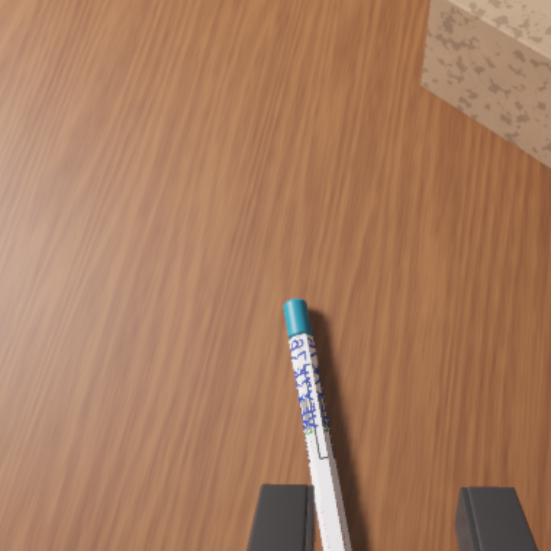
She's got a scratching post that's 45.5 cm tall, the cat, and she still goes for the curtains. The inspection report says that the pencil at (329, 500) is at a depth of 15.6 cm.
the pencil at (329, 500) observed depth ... 15.6 cm
